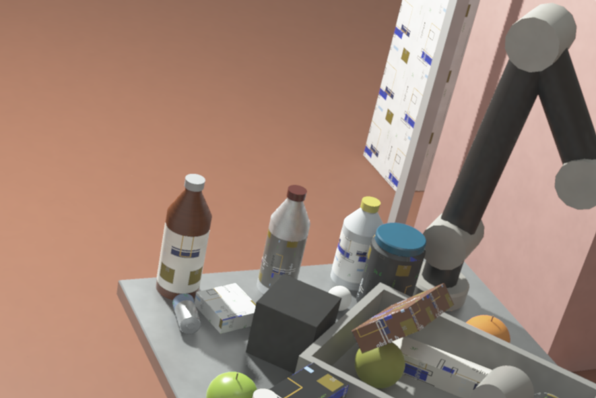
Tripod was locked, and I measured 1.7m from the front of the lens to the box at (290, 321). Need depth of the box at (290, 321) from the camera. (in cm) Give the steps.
Depth ≈ 170.0 cm (given)
Answer: 170.0 cm
